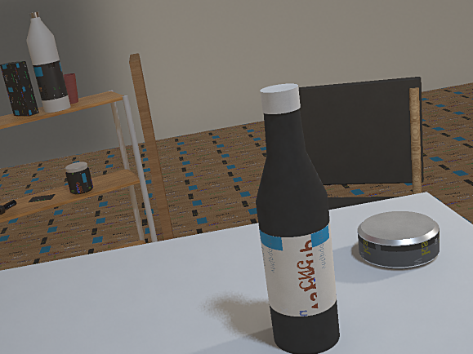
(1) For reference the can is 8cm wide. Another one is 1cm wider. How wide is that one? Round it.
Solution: 9cm
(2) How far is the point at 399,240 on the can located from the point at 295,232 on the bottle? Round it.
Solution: 19cm
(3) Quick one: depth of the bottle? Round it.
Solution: 48cm
